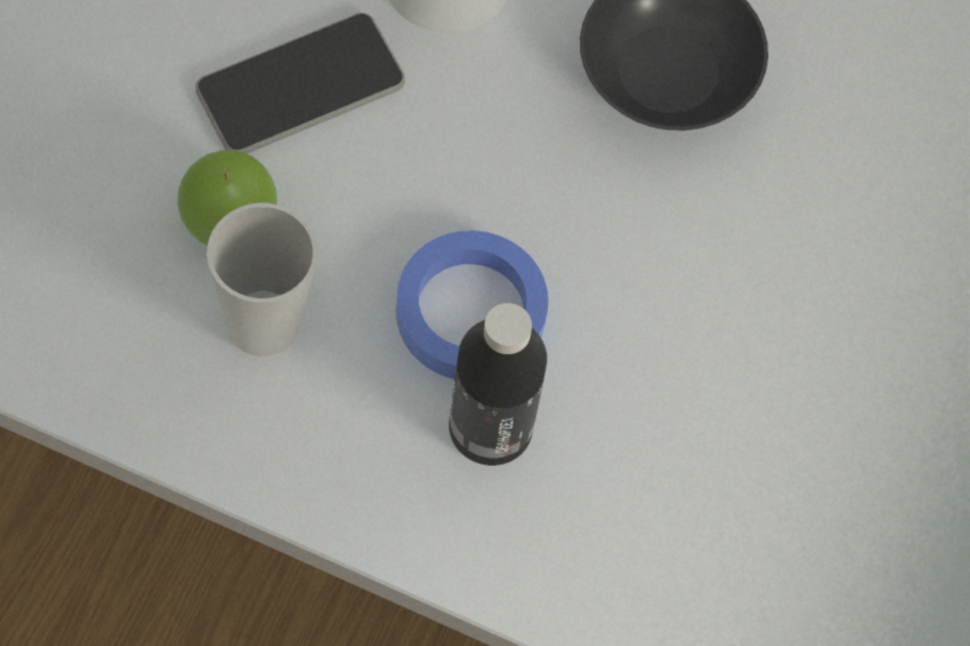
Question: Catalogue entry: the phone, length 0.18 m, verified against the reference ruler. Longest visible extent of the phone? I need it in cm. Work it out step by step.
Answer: Actual size = 18.0 cm, as given
There's nothing to calculate: the length is 18.0 cm.
